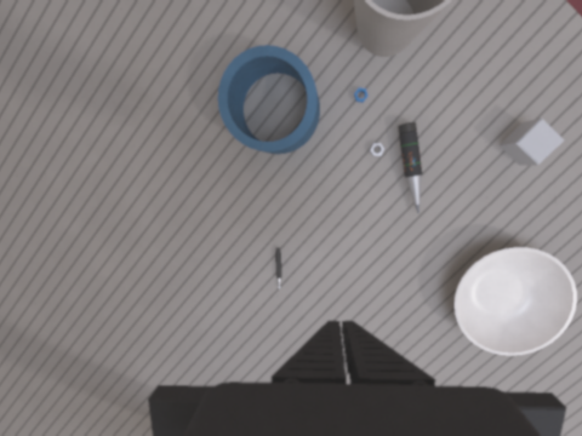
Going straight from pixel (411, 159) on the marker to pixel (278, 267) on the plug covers 191 mm.
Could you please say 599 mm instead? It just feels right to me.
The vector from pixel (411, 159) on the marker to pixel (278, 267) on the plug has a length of 191 mm.
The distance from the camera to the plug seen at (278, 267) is 337 mm.
